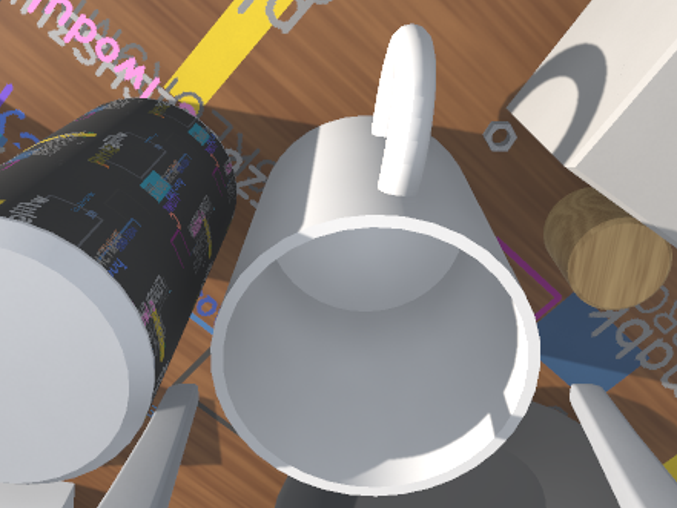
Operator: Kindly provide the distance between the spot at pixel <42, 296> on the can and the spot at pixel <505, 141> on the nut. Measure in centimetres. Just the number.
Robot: 17
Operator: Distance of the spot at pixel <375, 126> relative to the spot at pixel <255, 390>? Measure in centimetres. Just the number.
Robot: 9
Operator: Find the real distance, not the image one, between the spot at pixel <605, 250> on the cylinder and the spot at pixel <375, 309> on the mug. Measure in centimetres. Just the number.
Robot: 9
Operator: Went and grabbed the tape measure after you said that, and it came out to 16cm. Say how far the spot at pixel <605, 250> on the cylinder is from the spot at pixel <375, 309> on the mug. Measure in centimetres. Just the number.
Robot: 16
